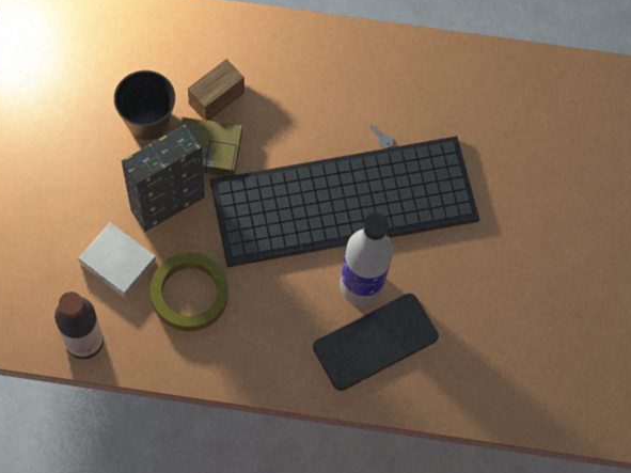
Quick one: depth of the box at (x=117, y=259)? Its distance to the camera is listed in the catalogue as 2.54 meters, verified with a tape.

2.54 meters

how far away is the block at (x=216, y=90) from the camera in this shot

2.63 meters

